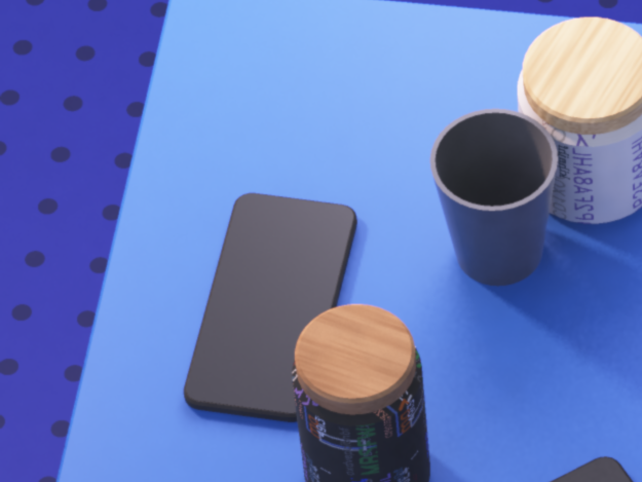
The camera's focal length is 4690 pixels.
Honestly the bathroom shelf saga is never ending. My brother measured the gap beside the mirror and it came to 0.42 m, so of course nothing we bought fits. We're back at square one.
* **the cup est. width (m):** 0.07
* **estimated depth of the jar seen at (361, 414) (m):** 2.57
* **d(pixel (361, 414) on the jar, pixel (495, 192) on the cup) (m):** 0.24
